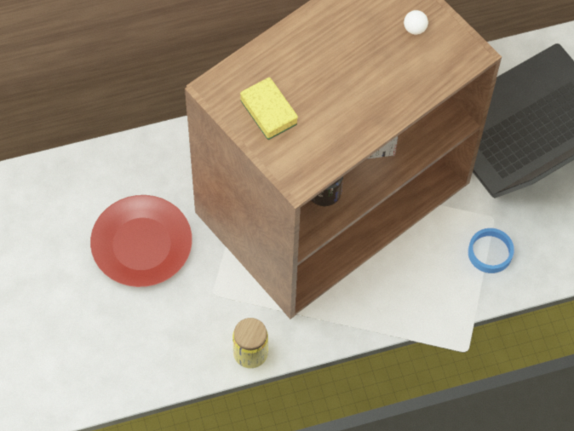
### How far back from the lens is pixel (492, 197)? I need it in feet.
It's 10.9 ft away.

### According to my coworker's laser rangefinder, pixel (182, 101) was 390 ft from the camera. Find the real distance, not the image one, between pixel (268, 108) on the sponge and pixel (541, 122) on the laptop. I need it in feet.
Just about 2.7 ft.

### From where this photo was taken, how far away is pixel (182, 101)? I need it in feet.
Roughly 11.9 ft. The 390 ft figure must have the wrong number or unit.

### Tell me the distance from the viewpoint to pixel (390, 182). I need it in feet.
Close to 10 ft.

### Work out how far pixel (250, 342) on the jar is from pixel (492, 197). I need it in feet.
2.1 ft

